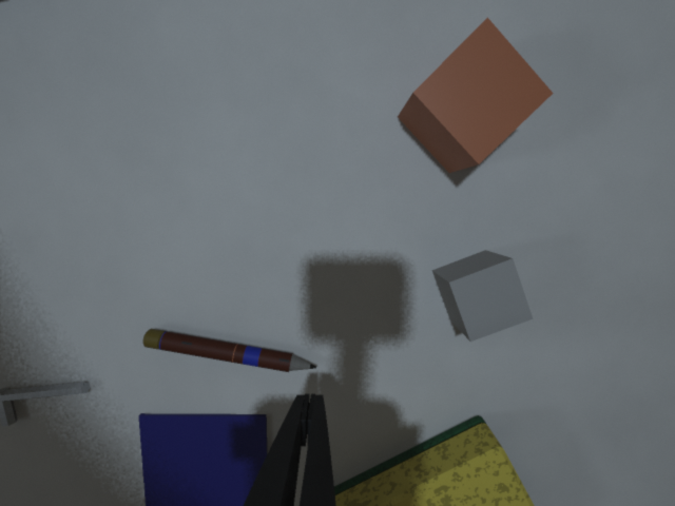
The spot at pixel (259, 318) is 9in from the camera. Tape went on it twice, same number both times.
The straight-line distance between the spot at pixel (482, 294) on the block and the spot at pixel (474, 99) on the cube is 4in.
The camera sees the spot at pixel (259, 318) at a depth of 9in.
